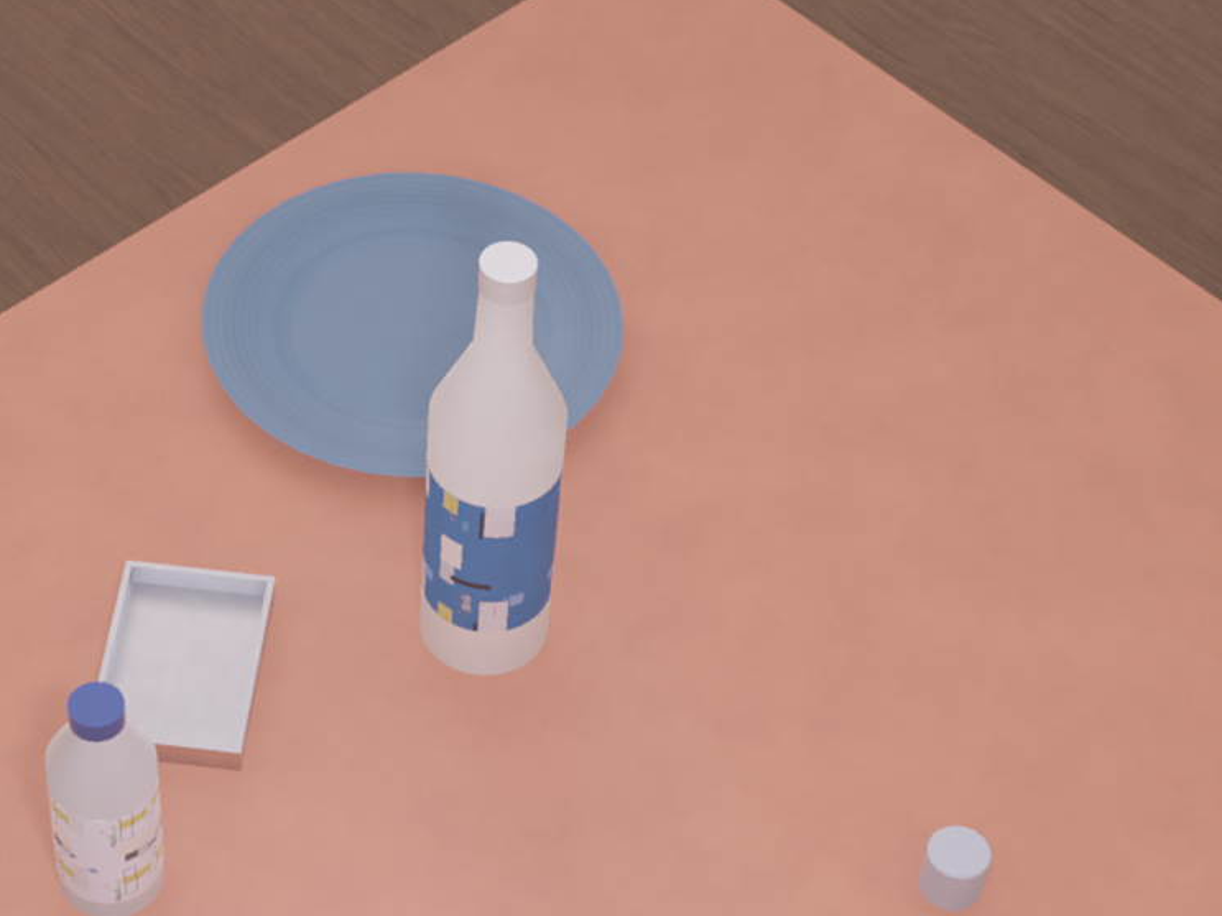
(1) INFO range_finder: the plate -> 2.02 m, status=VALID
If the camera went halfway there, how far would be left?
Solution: 1.01 m.
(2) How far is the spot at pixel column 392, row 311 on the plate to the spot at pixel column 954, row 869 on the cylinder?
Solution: 0.55 m.
